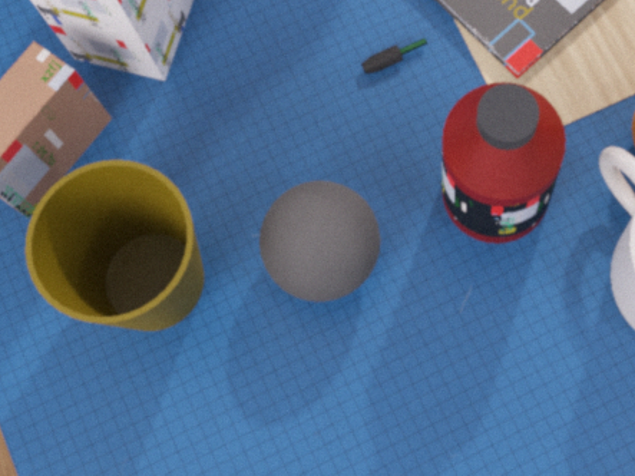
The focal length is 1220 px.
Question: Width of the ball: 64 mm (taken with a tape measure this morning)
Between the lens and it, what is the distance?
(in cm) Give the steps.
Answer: Real size ≈ 6.4 cm (your figure)
Endpoints: (278, 283), (362, 199)
Size in the image = sqrt((362 - 278)^2 + (283 - 199)^2) = 119 px
Depth = focal length * real size / size in the image = 1220 * 6.4 / 119 = 65.6 cm
